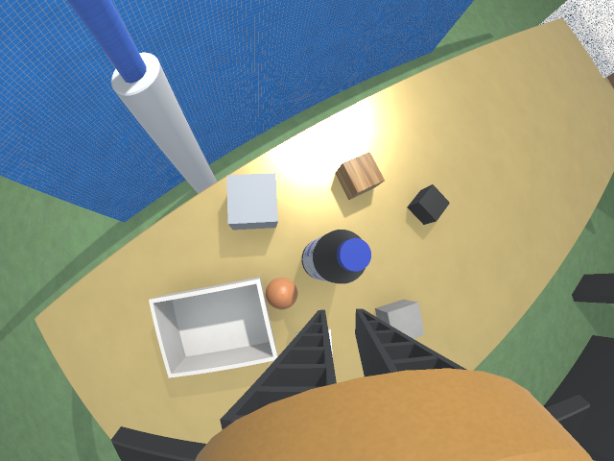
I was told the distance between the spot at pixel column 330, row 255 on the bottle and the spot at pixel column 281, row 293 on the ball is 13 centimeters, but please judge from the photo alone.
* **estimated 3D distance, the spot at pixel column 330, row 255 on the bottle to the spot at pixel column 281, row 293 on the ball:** 11.2 centimeters
